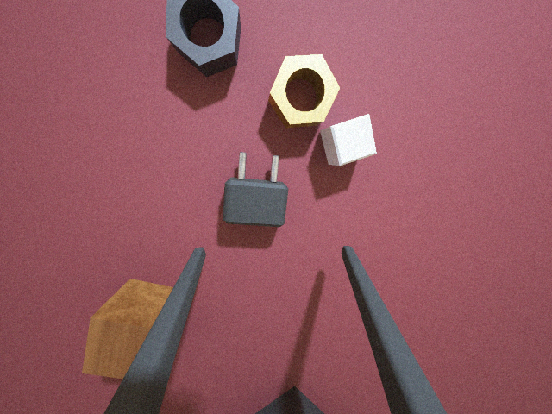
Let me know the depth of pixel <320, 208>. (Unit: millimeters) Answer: about 147 millimetres
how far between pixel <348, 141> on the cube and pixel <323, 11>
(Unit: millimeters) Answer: about 74 millimetres
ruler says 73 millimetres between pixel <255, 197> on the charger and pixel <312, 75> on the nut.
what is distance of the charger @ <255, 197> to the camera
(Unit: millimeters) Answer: about 121 millimetres
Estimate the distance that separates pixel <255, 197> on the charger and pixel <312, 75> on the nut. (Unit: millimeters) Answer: 73 millimetres
